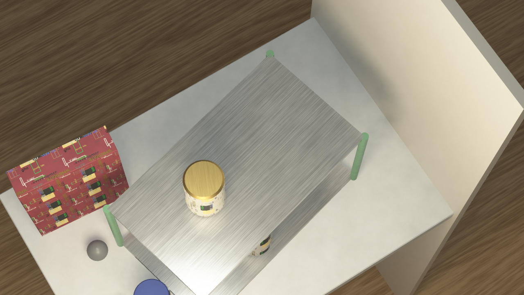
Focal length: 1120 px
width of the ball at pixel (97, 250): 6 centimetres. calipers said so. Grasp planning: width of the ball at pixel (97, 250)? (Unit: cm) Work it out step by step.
Actual size = 6.0 cm (from the question)
No estimate is needed, so the answer is 6.0 cm.
